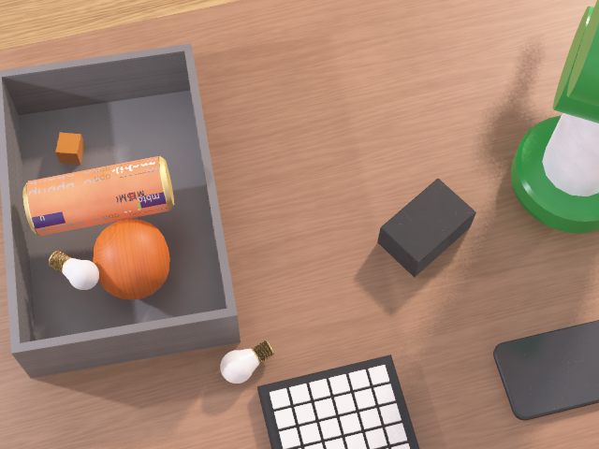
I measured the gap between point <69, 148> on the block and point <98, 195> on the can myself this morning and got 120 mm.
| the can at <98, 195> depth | 916 mm |
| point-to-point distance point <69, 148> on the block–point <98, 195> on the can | 120 mm |
